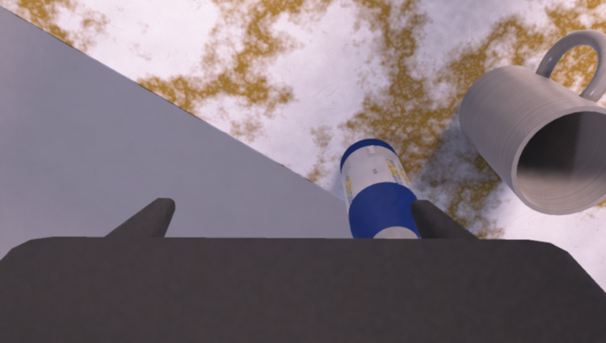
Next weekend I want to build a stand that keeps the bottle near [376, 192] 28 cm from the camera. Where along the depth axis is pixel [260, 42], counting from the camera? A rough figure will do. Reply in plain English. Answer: The camera is separated from pixel [260, 42] by 33 cm.
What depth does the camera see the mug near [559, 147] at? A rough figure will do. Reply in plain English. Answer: The distance from the camera to the mug near [559, 147] is 33 cm.
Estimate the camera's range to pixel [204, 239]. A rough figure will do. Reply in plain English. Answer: Pixel [204, 239] has a depth from the camera of 8 cm.
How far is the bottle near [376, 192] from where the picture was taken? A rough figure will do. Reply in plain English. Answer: The camera is separated from the bottle near [376, 192] by 29 cm.
